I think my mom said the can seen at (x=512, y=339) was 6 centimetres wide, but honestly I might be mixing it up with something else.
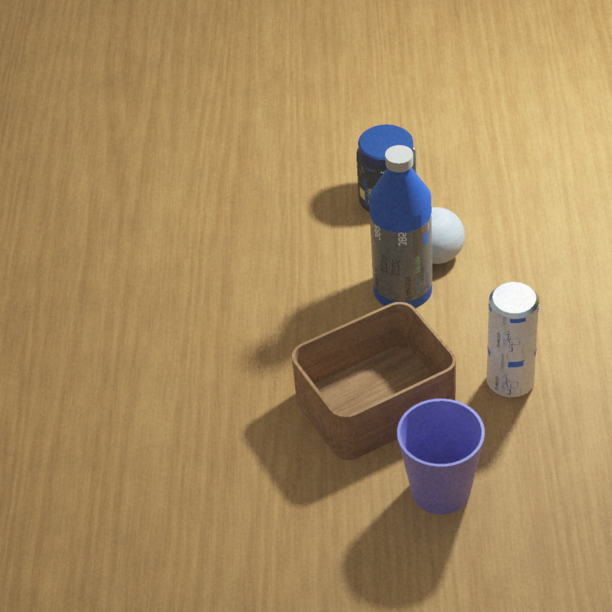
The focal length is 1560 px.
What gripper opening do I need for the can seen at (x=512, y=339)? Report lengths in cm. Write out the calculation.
Distance from the camera ~ 165.4 cm
Opposite edges: (488, 339), (537, 340)
Size in pixels = sqrt((537 - 488)**2 + (340 - 339)**2) = 49 px
Real size = distance from the camera * size in pixels / focal length = 165.4 * 49 / 1560 = 5.2 cm
